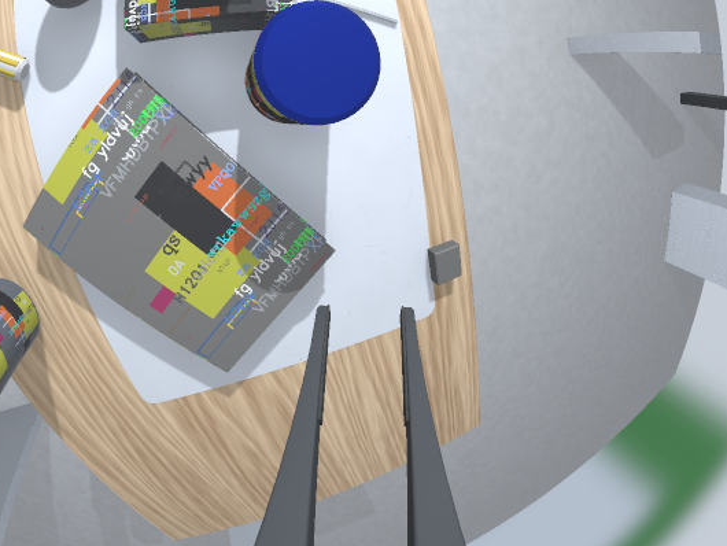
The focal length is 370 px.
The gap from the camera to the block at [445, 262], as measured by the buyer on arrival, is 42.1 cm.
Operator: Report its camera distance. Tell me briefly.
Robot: From what you told me, 42.1 cm.
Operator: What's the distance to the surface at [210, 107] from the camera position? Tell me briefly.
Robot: 28.9 cm from the camera.
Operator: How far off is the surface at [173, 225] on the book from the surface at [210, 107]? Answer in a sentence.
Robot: I get 11 cm.
